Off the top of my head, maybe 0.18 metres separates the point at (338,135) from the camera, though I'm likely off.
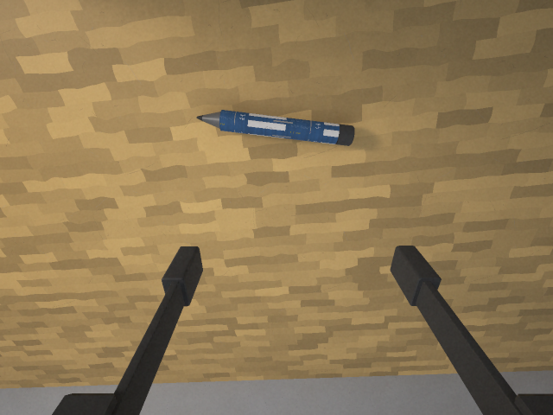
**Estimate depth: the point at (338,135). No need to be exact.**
0.2 metres

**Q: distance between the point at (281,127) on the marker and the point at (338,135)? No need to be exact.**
0.05 metres

